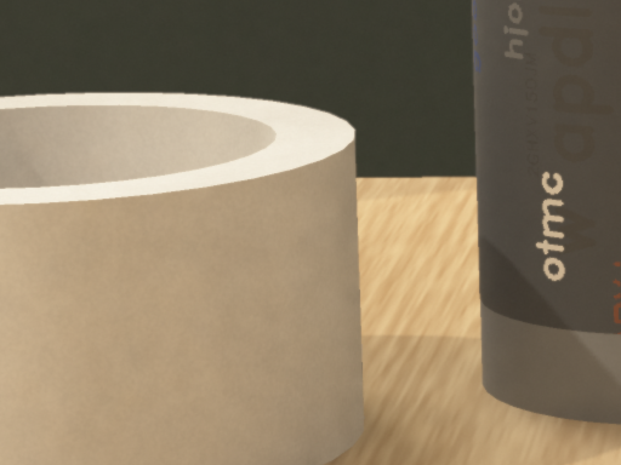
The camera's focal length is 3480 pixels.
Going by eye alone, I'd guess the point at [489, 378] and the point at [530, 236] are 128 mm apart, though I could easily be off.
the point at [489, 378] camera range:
584 mm.
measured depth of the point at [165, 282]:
516 mm.
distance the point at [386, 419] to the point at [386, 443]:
15 mm.
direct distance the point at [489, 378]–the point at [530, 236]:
31 mm.
